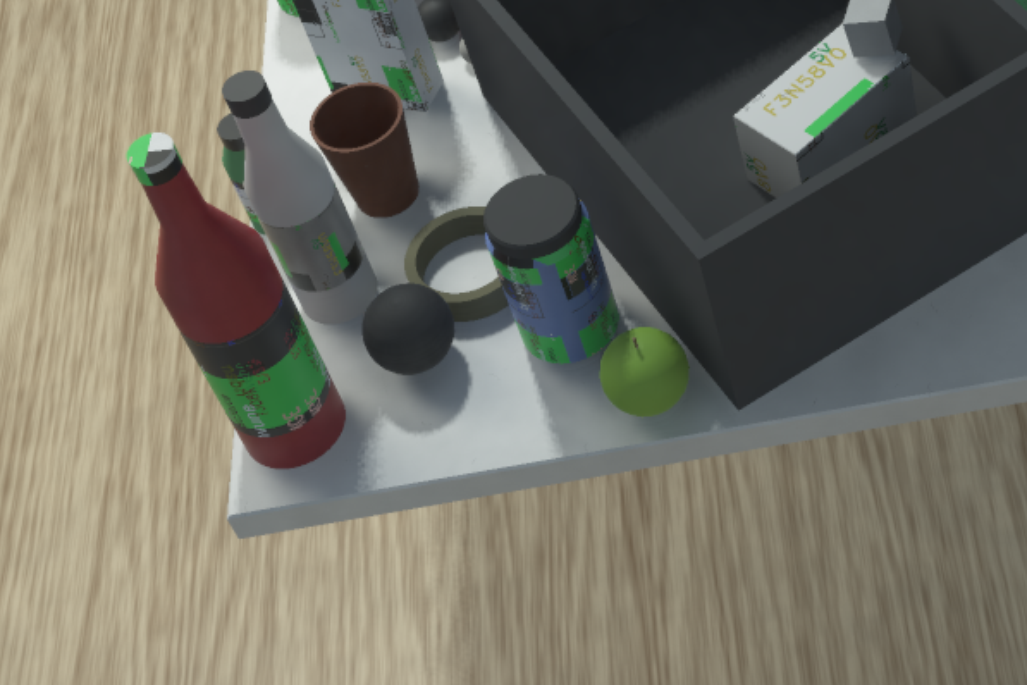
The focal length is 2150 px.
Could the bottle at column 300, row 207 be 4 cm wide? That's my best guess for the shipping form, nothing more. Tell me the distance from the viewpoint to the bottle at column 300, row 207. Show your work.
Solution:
Real size ≈ 5.7 cm
Endpoints: (257, 213), (331, 179)
Size in the image = sqrt((331 - 257)^2 + (213 - 179)^2) = 81 px
Depth = focal length * real size / size in the image = 2150 * 5.7 / 81 = 151.3 cm
